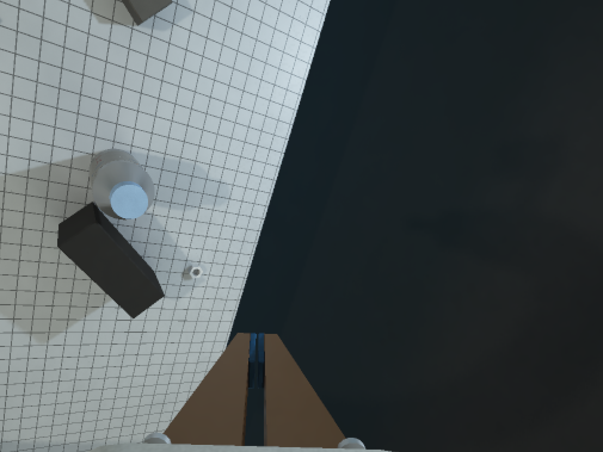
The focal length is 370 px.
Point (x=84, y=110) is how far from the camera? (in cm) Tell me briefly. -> The depth is 35.1cm.
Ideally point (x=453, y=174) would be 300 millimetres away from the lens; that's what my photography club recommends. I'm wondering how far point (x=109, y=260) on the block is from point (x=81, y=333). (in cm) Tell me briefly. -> I'd say 14.7cm.
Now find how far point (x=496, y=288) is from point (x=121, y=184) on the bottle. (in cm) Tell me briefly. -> Approximately 52.3cm.
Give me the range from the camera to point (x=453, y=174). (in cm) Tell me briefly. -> Point (x=453, y=174) sits about 64.8cm away.
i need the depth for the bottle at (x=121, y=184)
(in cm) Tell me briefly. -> It's about 29.4cm away.
